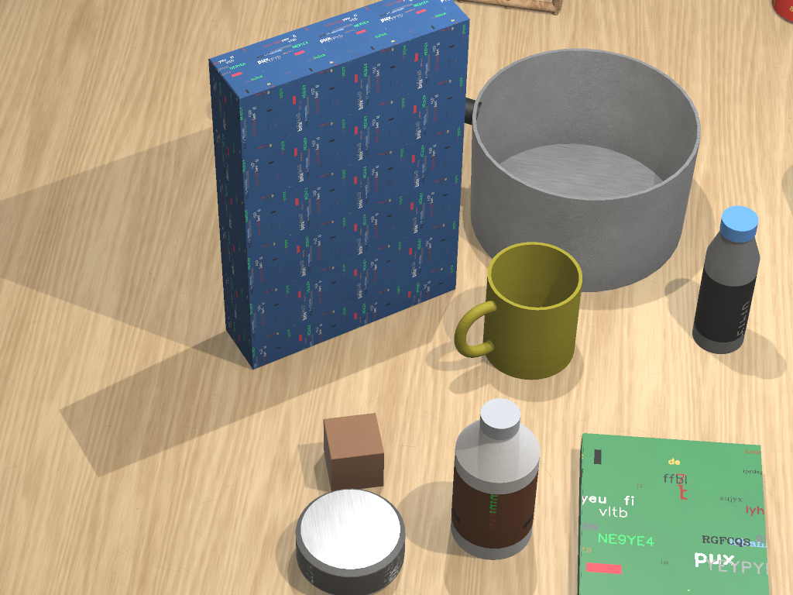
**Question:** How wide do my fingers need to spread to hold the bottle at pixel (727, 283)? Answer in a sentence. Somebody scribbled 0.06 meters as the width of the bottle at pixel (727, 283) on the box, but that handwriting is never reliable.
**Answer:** The bottle at pixel (727, 283) has a width of 0.04 meters.

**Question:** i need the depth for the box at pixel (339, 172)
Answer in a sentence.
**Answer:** The box at pixel (339, 172) sits 1.65 meters from the camera.

